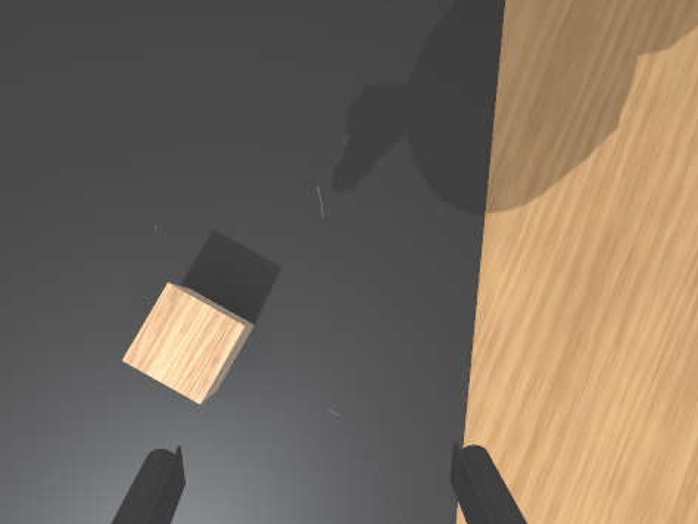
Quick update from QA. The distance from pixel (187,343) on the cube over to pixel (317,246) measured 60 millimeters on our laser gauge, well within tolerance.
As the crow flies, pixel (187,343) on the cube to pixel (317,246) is 60 millimeters.
